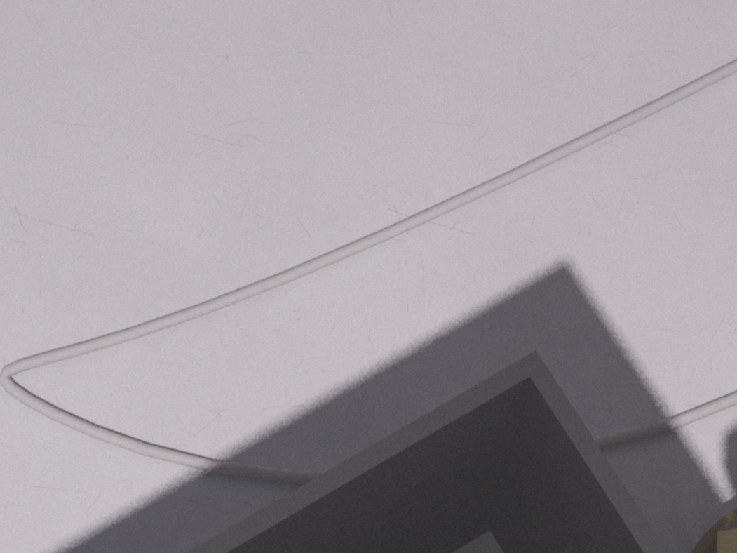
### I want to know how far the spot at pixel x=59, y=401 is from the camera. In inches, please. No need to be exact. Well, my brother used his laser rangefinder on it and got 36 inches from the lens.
36

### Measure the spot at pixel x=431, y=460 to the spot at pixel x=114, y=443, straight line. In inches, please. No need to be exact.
10

